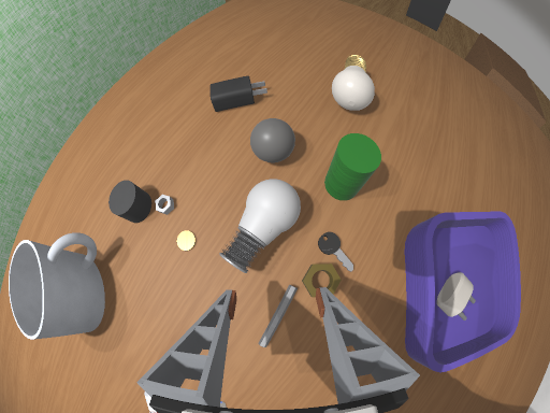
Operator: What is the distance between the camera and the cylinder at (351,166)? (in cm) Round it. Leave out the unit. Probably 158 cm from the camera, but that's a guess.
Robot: 14
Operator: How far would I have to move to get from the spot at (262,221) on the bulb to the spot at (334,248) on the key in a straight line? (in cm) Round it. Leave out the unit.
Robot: 7
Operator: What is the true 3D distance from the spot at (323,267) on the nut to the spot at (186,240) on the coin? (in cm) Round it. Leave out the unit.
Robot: 12
